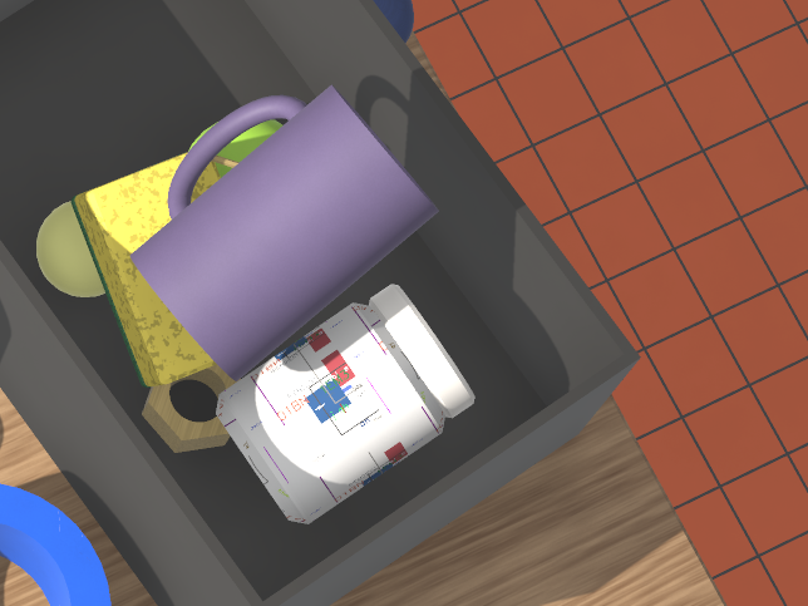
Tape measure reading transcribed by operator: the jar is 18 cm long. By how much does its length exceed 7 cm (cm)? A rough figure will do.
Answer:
11 cm.
